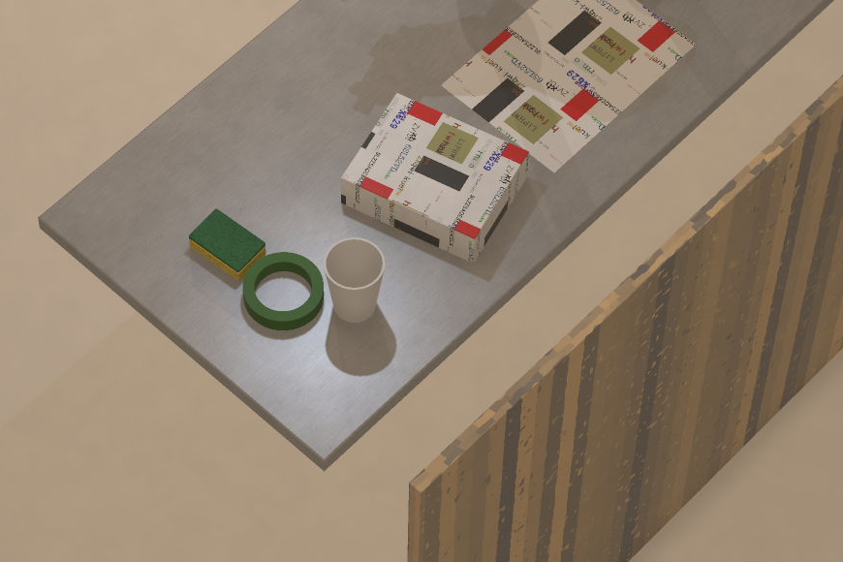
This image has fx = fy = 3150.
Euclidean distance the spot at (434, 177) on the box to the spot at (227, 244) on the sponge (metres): 0.29
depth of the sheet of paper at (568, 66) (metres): 4.37
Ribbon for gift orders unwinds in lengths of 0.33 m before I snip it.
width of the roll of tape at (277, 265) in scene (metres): 0.1
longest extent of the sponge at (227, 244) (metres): 0.09
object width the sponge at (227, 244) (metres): 0.06
